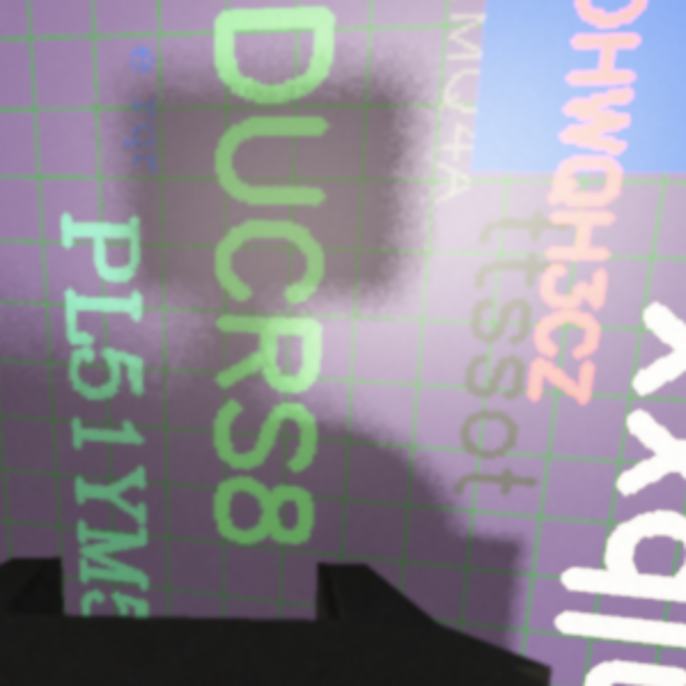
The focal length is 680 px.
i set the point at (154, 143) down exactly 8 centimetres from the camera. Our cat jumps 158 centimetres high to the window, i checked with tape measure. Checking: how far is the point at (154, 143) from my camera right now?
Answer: The depth is 8 centimetres.
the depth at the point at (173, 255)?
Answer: 8 centimetres from the camera.
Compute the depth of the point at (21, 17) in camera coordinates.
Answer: The camera is 8 centimetres from the point at (21, 17).
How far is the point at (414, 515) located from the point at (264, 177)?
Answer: Straight line: 5 centimetres.
